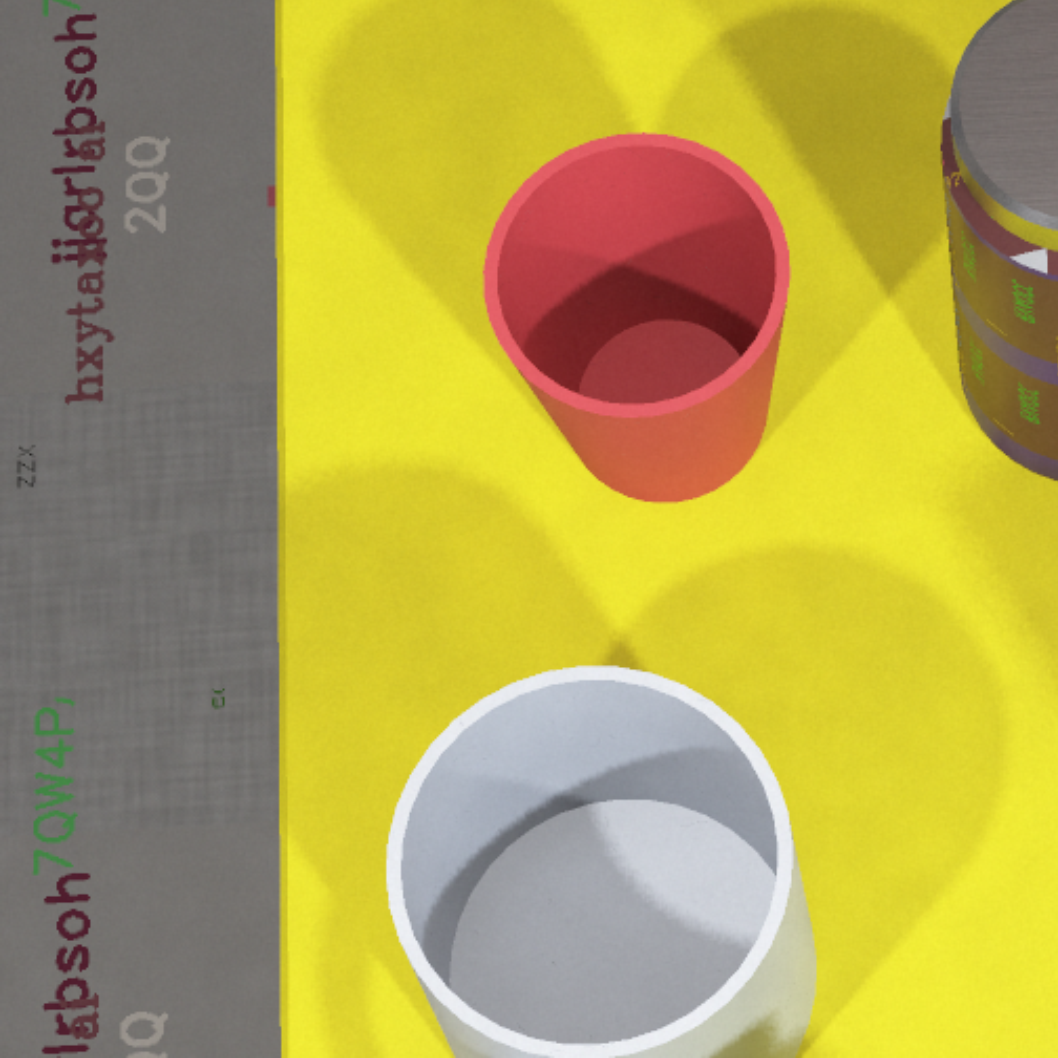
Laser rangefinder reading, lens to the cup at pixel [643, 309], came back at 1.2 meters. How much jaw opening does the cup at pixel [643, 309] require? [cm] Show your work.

Depth: about 120.0 cm (your figure)
Opposite edges: (534, 394), (780, 222)
Apparent span = sqrt((780 - 534)^2 + (394 - 222)^2) = 300 px
Focal length: about 5490 px
True span = depth * apparent span / focal length = 120.0 * 300 / 5490 = 6.6 cm
